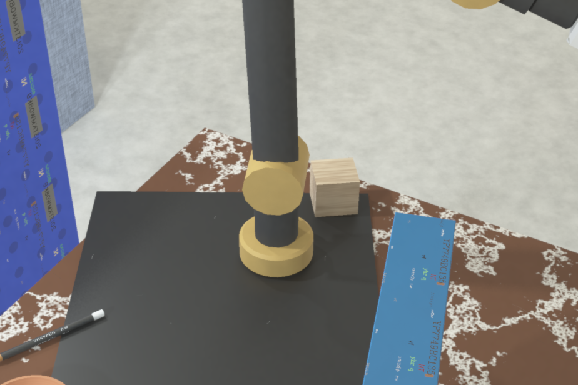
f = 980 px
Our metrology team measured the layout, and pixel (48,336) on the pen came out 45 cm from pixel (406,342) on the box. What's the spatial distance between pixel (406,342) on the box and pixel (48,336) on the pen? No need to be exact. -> 45 cm, as you mentioned.
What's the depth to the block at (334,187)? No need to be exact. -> That's 105 cm.
